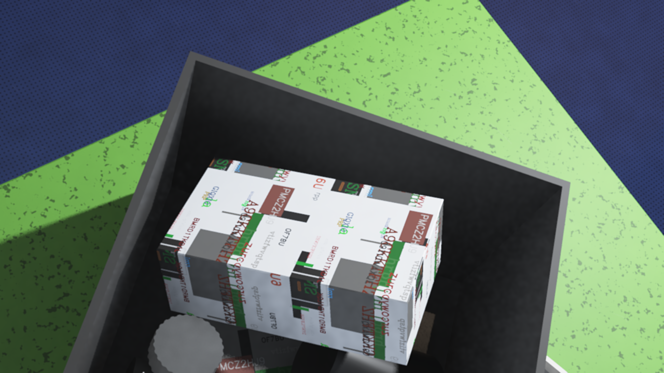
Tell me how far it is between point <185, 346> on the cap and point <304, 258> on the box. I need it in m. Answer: 0.113
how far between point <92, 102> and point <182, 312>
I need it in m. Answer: 1.209
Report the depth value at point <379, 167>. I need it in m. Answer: 0.75
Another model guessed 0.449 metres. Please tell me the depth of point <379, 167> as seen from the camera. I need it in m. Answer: 0.75
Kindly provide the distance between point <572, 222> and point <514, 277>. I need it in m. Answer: 0.238
